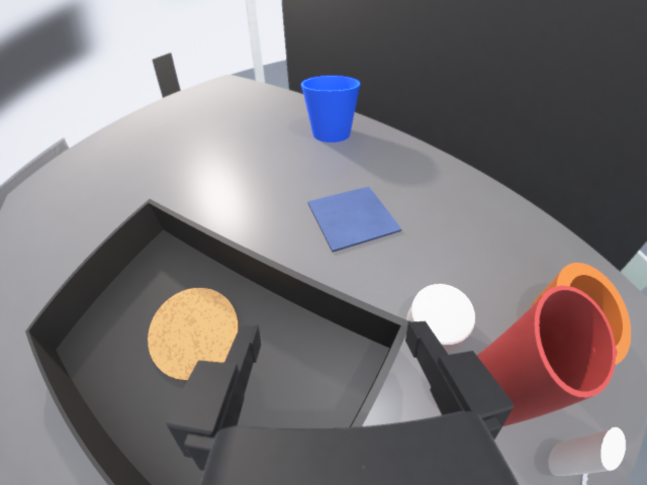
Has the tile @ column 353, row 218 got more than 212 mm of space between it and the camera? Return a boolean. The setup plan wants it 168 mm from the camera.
True
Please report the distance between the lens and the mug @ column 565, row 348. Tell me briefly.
Its depth is about 128 mm.
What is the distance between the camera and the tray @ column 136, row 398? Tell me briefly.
Looks like 168 mm.
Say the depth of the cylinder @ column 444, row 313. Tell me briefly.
195 mm, roughly.
